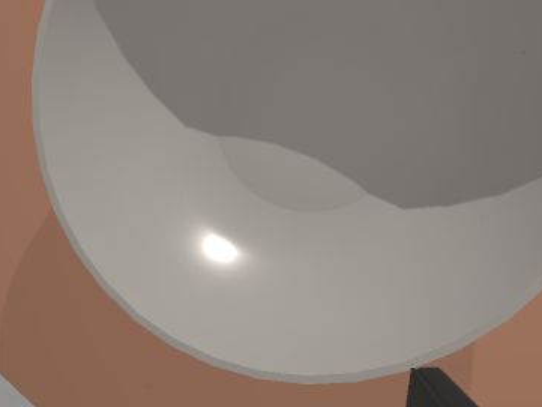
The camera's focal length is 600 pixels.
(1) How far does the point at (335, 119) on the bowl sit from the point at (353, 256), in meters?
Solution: 0.053 m
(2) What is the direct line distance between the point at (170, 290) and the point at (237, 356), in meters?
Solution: 0.038 m
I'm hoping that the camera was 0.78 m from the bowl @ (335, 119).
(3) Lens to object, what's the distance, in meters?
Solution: 0.243 m
